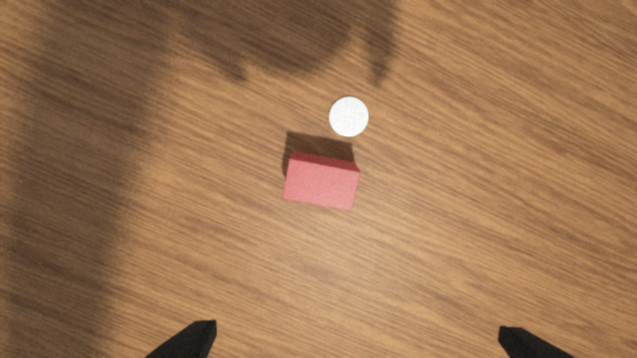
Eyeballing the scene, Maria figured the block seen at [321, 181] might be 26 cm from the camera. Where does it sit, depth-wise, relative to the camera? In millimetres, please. 209 mm.
